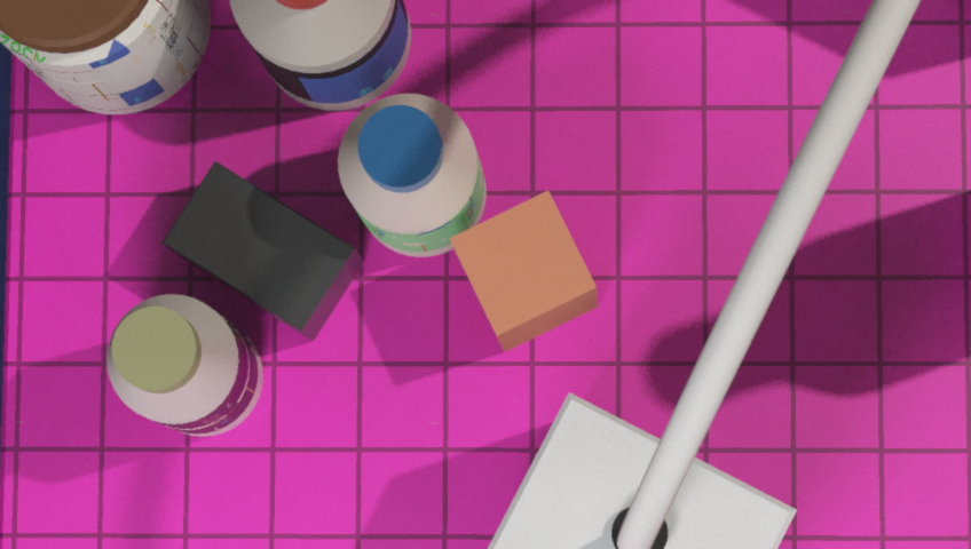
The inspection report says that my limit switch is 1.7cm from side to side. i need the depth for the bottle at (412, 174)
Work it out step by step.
Physical size ~ 5.0 cm
Edges: (358, 211), (471, 137)
Size in the image = sqrt((471 - 358)**2 + (211 - 137)**2) = 135 px
Focal length ~ 2680 px
Distance = focal length * physical size / size in the image = 2680 * 5.0 / 135 = 99.3 cm
